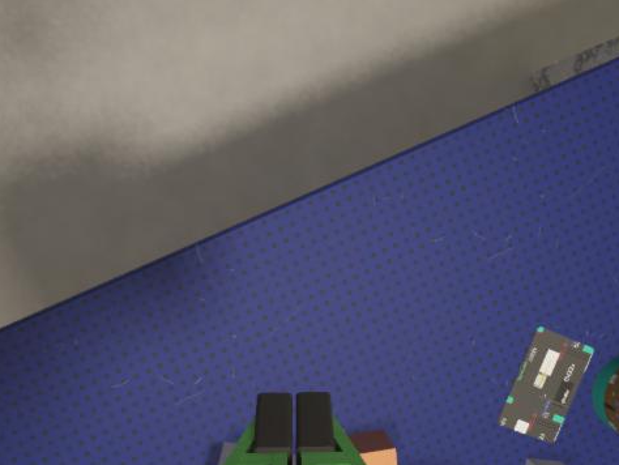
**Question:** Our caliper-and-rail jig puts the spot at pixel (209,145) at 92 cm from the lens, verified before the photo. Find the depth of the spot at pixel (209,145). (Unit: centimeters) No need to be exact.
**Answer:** 92

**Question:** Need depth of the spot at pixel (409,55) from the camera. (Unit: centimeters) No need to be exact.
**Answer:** 95

